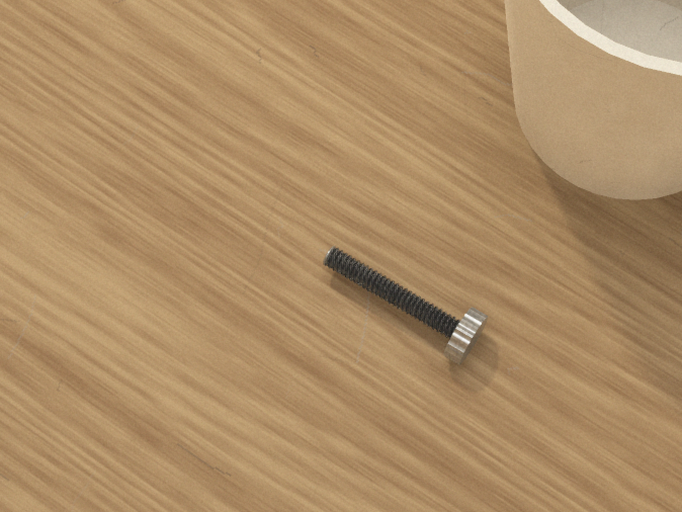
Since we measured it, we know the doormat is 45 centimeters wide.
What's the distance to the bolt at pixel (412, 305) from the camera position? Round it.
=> 43 centimeters
